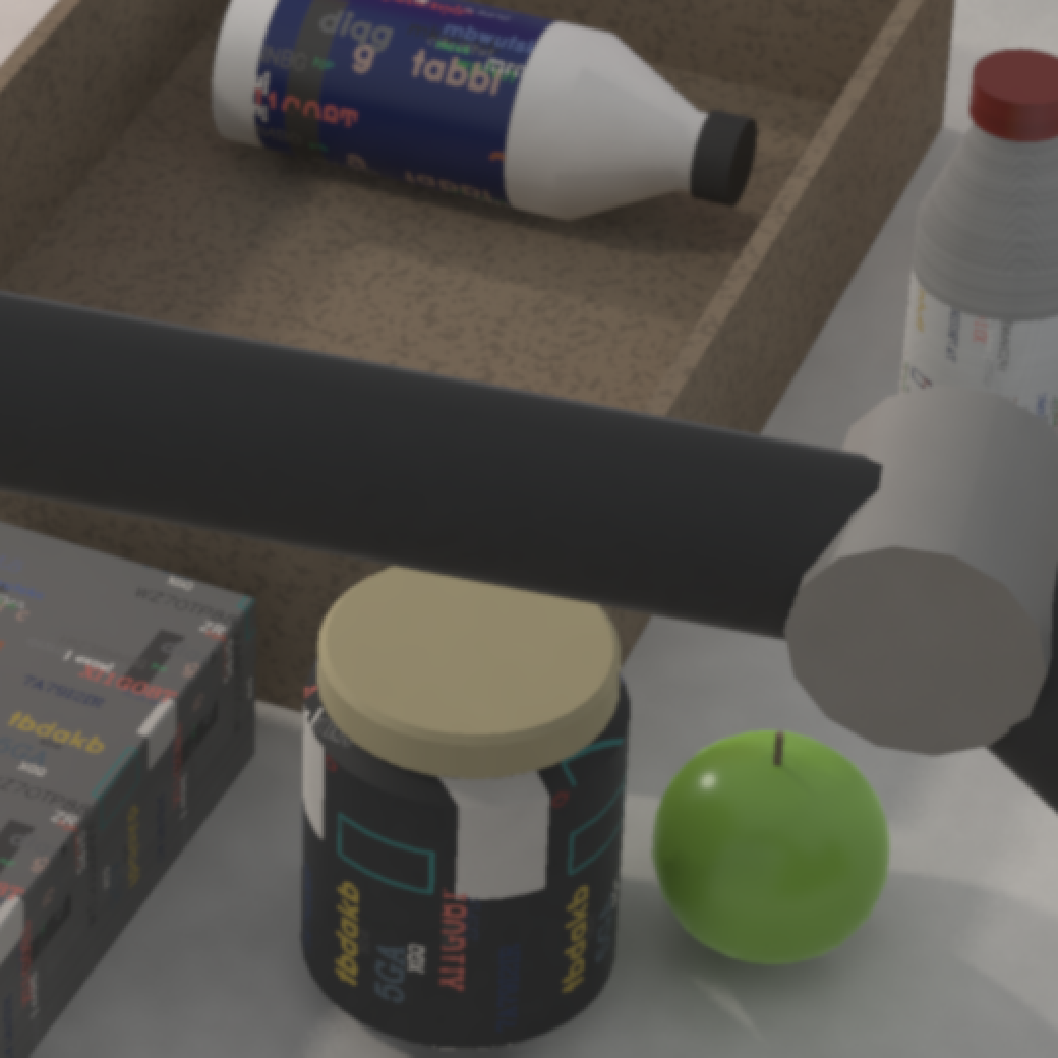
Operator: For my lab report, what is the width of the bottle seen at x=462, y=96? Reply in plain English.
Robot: Somewhere near 0.06 metres.
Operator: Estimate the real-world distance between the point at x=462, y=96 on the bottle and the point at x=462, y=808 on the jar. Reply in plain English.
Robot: Roughly 0.4 metres.
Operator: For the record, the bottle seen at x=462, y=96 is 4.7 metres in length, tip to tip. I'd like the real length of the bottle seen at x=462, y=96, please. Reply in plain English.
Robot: Roughly 0.18 metres. The 4.7 metres figure must have the wrong number or unit.
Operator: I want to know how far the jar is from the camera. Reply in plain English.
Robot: Its depth is about 1.32 metres.
